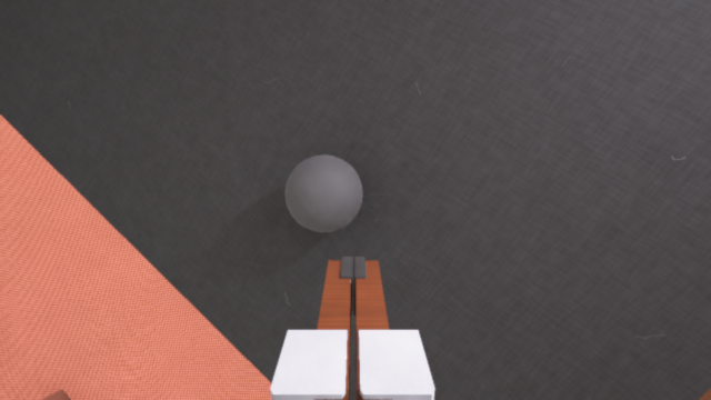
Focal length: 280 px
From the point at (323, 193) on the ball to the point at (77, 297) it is 2.126 m.
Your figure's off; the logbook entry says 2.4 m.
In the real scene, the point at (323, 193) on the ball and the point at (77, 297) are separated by 2.4 m, point to point.
